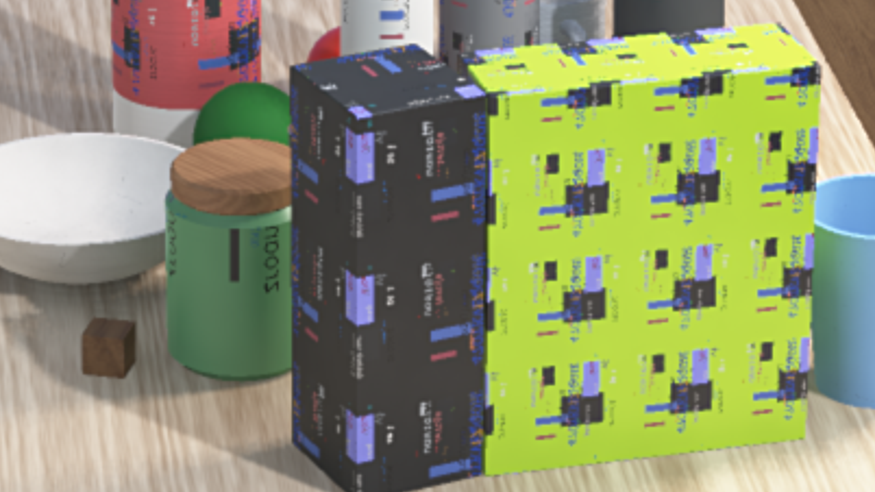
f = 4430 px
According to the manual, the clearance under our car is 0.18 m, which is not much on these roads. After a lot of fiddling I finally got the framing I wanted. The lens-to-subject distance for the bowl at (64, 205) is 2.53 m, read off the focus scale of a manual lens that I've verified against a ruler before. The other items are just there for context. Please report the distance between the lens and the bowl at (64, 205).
2.53 m
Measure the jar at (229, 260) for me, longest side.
0.13 m
